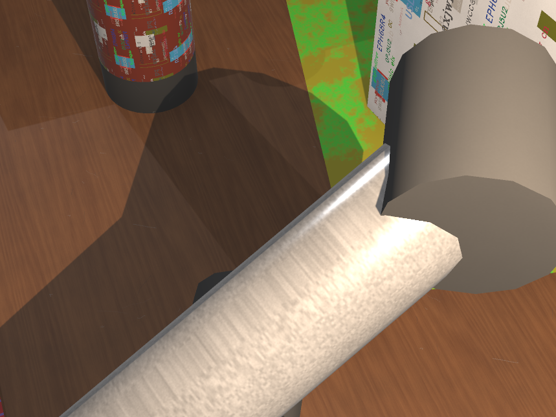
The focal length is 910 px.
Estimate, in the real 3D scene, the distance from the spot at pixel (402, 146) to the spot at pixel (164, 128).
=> 55.5 cm.
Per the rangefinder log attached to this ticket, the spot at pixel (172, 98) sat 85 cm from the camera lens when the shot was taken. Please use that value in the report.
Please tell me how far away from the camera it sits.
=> 85 cm.
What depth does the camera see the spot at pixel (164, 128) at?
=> 84.4 cm.
